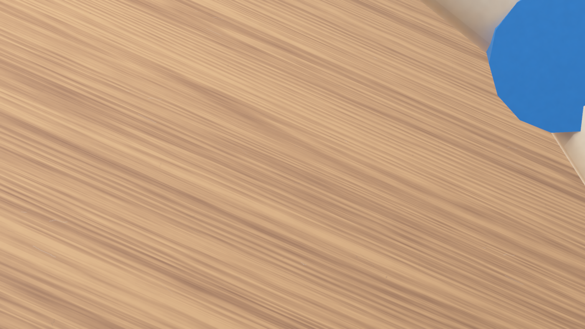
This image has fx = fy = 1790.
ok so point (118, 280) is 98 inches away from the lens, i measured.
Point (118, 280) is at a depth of 98 inches.
